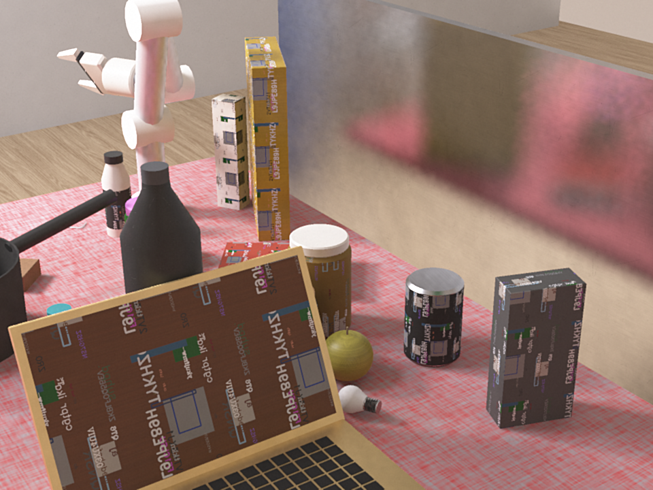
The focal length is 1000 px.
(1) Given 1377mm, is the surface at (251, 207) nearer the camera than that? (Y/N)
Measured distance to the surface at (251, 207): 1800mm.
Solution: N
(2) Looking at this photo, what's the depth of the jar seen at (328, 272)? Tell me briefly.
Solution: 1329mm.
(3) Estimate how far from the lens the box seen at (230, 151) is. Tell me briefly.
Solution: 1746mm.
